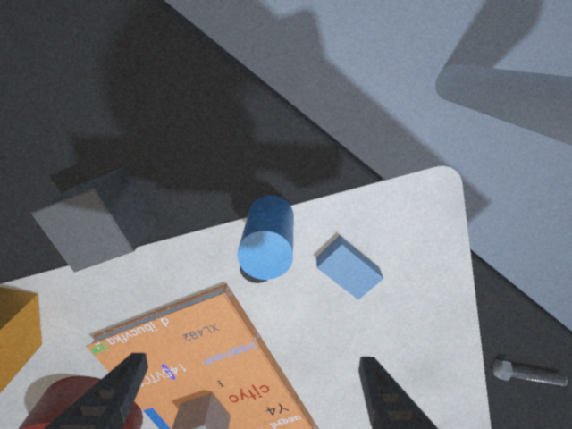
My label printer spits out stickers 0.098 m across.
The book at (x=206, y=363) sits 0.319 m from the camera.
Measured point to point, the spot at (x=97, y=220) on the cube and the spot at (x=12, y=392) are 0.262 m apart.
